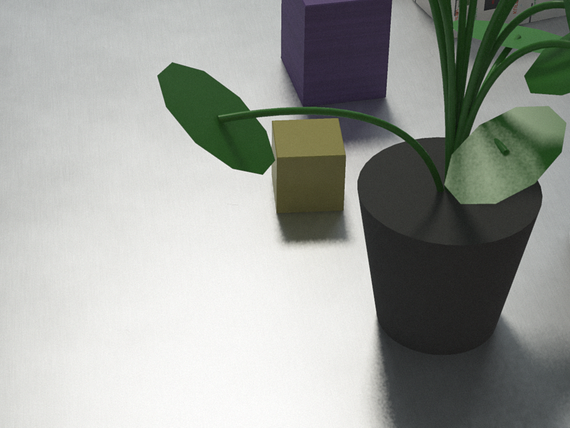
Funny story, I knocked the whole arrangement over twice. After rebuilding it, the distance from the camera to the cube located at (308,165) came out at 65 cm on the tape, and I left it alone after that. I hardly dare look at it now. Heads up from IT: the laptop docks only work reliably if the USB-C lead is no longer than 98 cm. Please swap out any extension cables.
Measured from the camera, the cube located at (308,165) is 65 cm away.
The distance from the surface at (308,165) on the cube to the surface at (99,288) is 12 cm.
